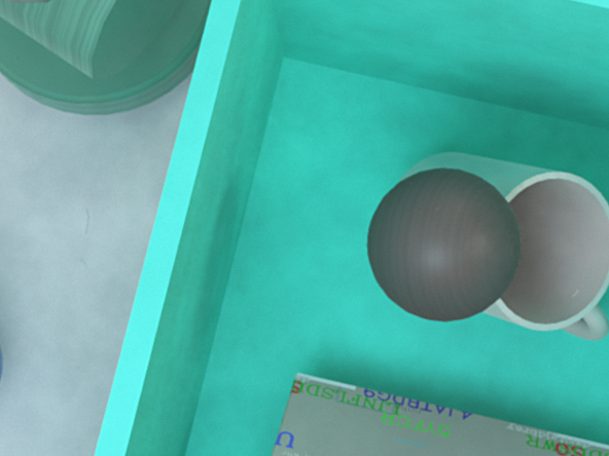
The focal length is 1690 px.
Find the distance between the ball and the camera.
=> 70 centimetres
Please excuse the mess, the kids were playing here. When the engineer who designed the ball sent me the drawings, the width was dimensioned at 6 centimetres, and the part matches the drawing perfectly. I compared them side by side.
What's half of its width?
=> 3 centimetres
